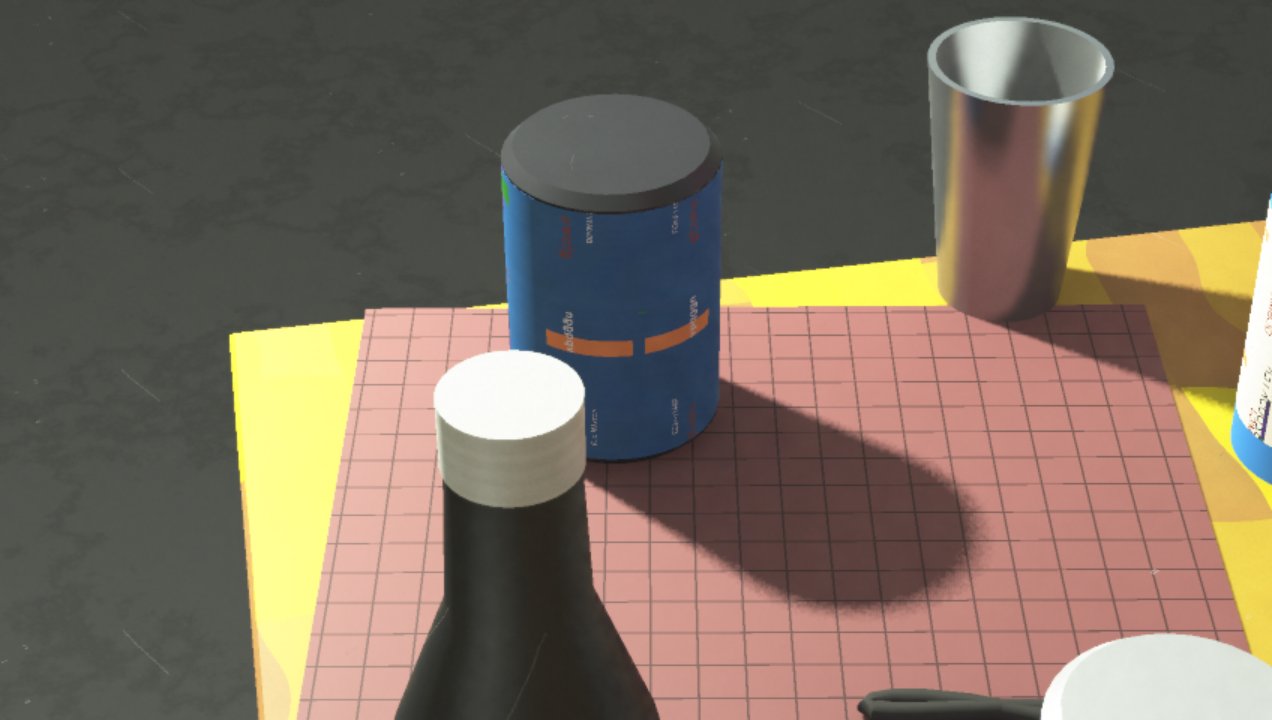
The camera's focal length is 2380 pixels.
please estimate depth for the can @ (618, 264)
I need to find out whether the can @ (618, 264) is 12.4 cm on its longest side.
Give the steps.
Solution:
Physical size ≈ 12.6 cm
Edge pixels: (612, 95), (612, 462)
Size in the image = 462 − 95 = 367 px
Distance = focal length × physical size ÷ size in the image = 2380 × 12.6 ÷ 367 = 81.7 cm
